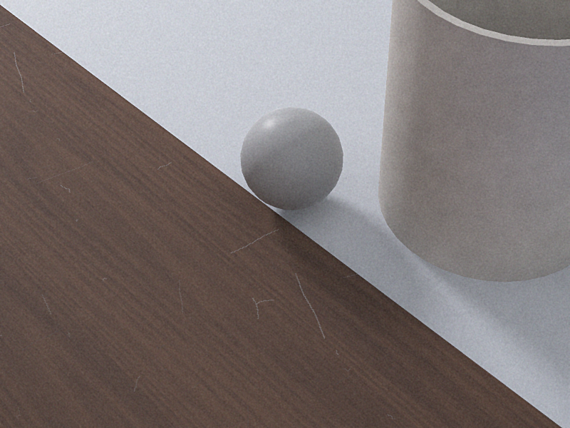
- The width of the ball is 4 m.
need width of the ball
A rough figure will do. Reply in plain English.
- It looks closer to 4 centimetres, so I'd double-check that 4 m.
